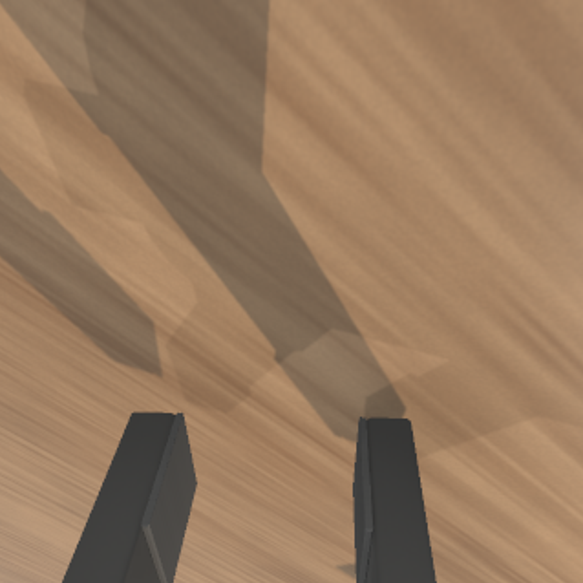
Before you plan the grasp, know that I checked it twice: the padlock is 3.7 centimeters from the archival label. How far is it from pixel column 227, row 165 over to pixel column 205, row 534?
14.4 centimeters.
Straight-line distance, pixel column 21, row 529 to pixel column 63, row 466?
10.1 centimeters.
